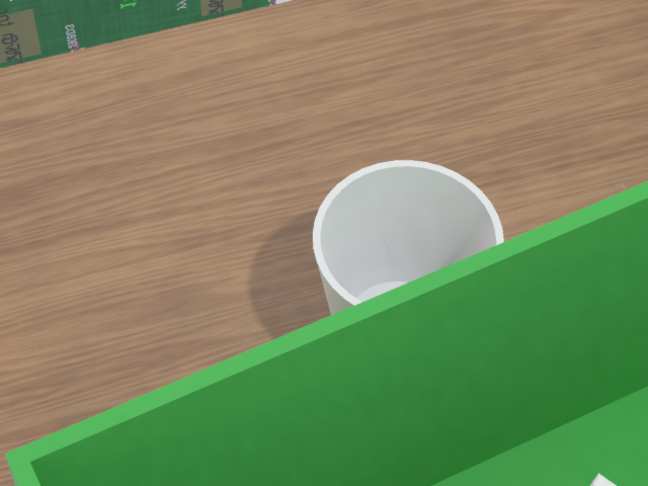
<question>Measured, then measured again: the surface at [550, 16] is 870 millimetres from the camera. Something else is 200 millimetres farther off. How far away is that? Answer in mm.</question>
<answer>1070</answer>
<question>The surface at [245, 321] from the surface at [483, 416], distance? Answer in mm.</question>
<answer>130</answer>
